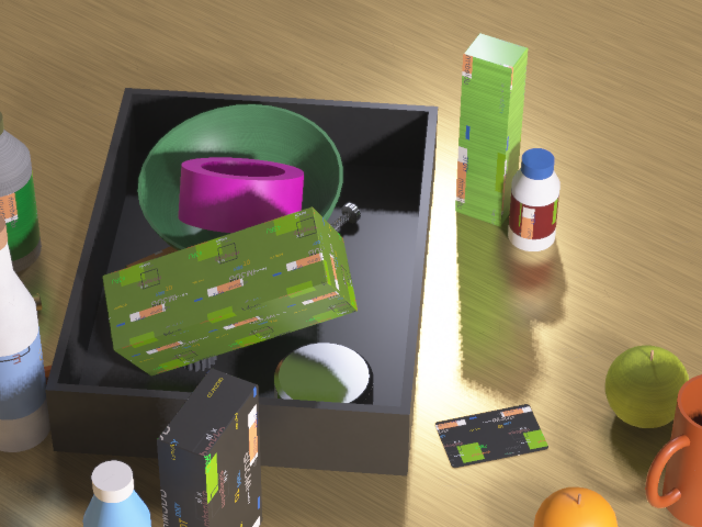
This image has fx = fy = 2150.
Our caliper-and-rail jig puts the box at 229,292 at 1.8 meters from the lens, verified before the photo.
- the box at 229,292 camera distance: 1.8 meters
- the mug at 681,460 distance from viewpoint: 1.7 meters
